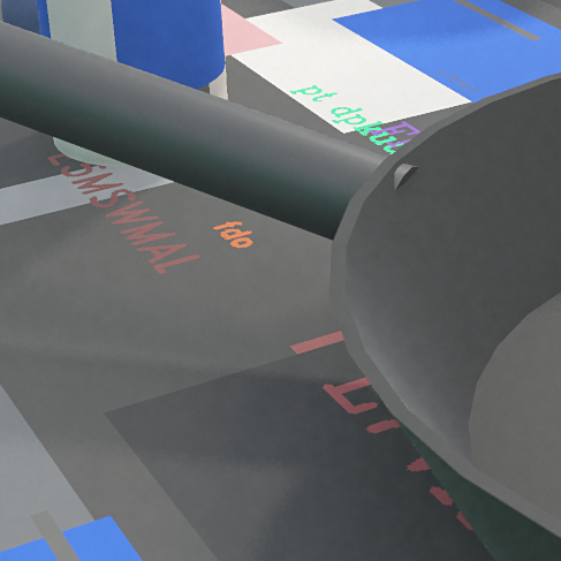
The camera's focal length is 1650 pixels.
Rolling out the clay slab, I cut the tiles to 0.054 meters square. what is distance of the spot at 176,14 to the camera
approximately 0.458 meters
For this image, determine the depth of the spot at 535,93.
approximately 0.394 meters
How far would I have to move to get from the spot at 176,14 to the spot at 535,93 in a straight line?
approximately 0.114 meters
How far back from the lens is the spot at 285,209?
approximately 0.365 meters
